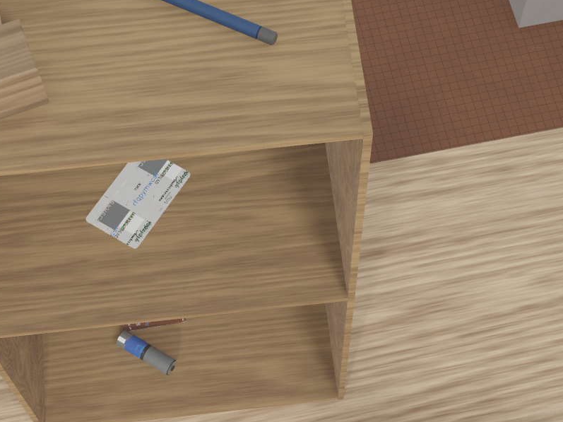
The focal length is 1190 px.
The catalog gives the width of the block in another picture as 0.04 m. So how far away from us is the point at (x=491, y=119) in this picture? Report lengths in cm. Approximately 223.7 centimeters.
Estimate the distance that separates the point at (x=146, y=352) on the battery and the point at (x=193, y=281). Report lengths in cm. Approximately 26.3 centimeters.
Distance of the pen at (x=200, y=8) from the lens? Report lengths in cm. Approximately 78.6 centimeters.
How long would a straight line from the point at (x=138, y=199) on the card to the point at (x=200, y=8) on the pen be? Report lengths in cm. Approximately 28.8 centimeters.
